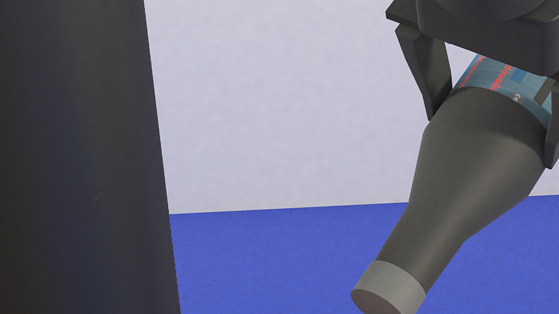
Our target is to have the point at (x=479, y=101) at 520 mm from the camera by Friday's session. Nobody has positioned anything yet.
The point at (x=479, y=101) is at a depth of 571 mm.
